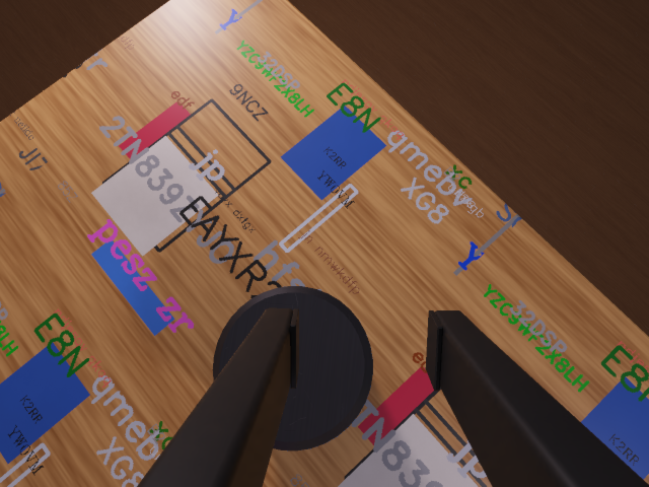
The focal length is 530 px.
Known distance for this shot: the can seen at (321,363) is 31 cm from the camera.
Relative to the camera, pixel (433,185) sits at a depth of 49.2 cm.
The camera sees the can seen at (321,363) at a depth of 31 cm.
